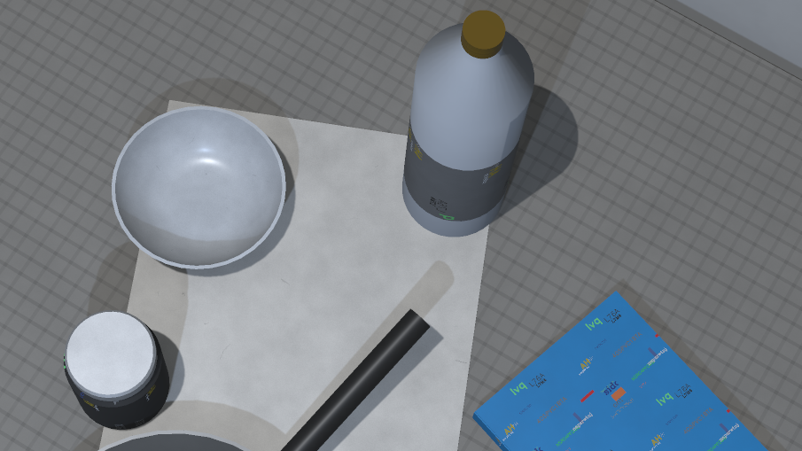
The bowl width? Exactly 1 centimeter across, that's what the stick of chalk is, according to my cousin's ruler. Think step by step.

Distance: about 152.2 cm
Edge pixels: (112, 187), (285, 187)
Span in pixels = 285 - 112 = 173 px
Focal length: about 1830 px
Real span = distance * span in pixels / focal length = 152.2 * 173 / 1830 = 14.4 cm
